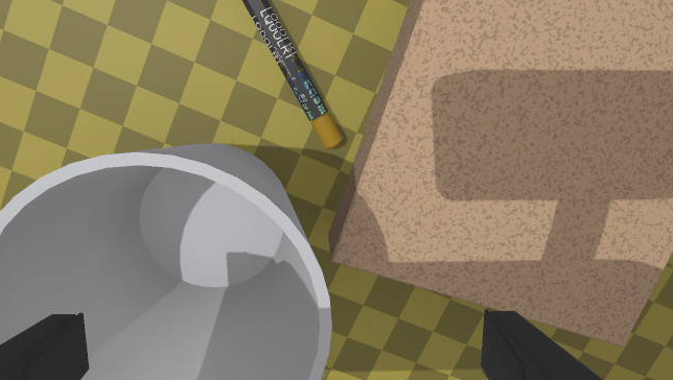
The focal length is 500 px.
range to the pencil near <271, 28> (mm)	173
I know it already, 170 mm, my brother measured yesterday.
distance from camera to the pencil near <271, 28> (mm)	170
